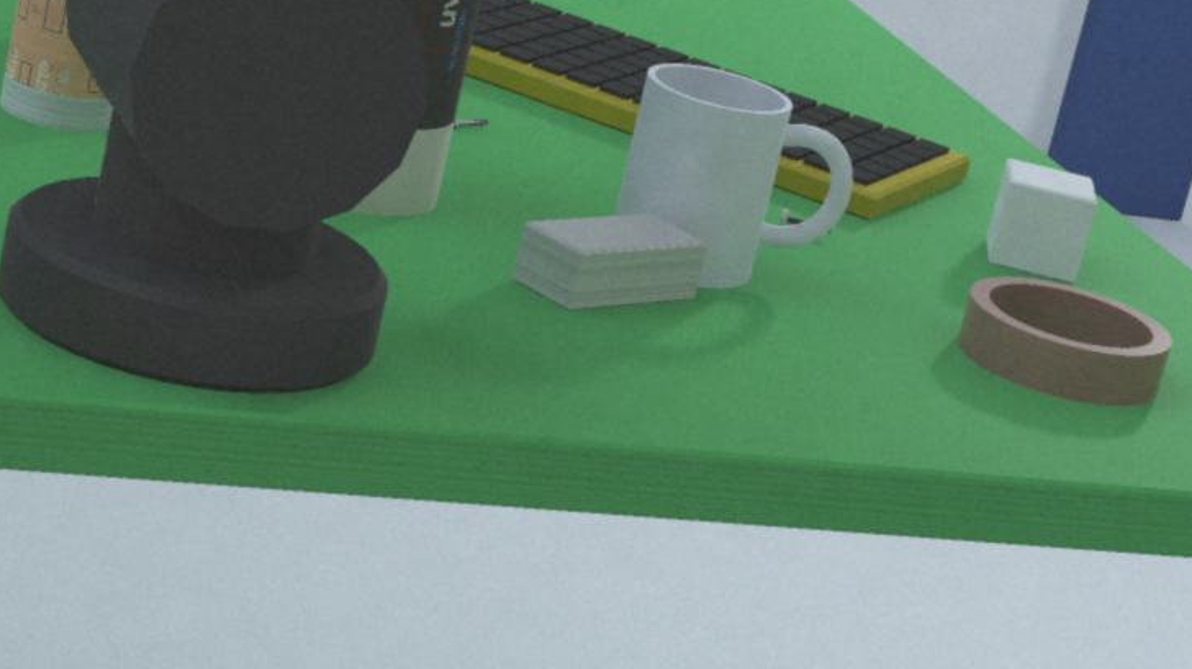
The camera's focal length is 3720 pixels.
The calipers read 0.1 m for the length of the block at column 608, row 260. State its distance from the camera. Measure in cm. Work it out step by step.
Actual span = 10.0 cm (your figure)
Endpoints: (514, 268), (703, 255)
Span in the image = sqrt((703 - 514)^2 + (268 - 255)^2) = 189 px
Distance from the camera = focal length * actual span / span in the image = 3720 * 10.0 / 189 = 196.8 cm
